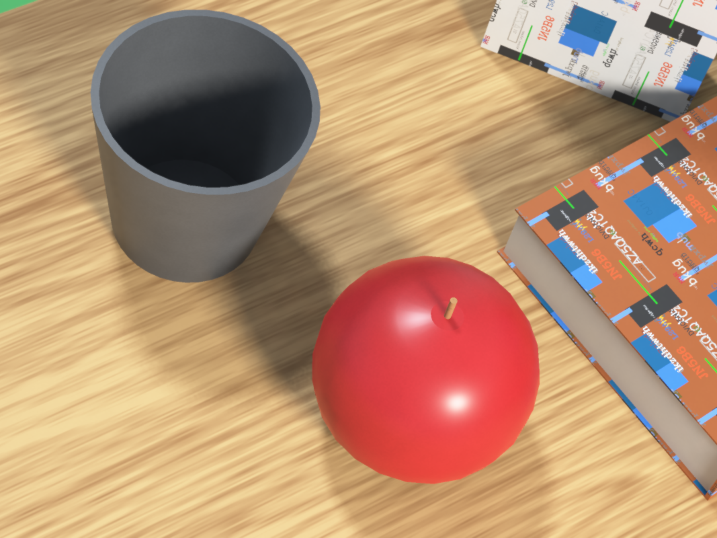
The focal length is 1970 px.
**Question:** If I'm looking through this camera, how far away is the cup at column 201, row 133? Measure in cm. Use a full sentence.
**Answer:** The z-distance from the camera to the cup at column 201, row 133 is 76.9 cm.

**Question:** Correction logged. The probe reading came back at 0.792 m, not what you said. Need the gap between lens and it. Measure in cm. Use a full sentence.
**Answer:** The cup at column 201, row 133 is at a depth of 79.2 cm.

